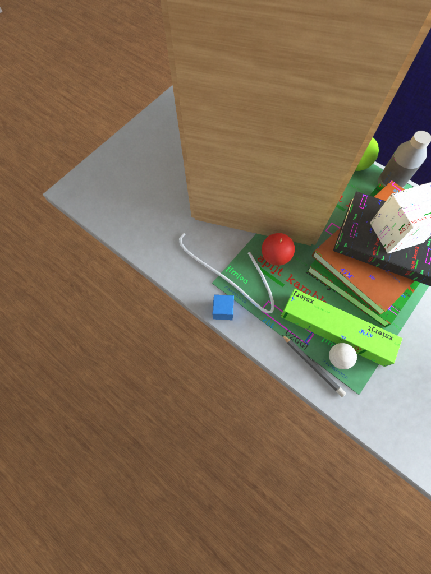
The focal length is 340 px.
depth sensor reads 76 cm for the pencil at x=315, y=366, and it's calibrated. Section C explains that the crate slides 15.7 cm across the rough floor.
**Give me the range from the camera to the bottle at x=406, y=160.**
approx. 84.1 cm

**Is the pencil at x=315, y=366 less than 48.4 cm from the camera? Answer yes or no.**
no

